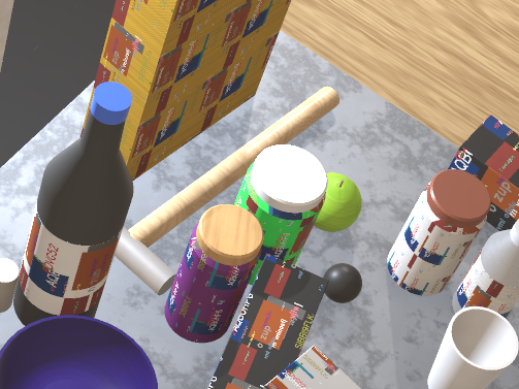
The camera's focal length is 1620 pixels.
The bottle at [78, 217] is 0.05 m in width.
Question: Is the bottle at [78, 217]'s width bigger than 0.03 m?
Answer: Yes

